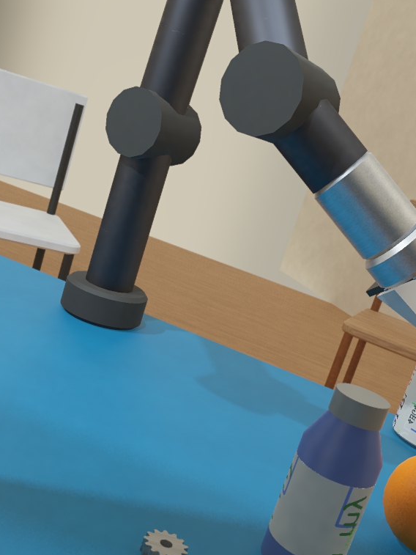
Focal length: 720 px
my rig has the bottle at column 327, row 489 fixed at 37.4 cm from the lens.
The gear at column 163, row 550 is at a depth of 36 cm.
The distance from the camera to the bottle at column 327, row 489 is 37.4 cm.
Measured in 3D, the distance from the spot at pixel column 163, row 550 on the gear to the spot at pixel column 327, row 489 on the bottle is 9.1 cm.
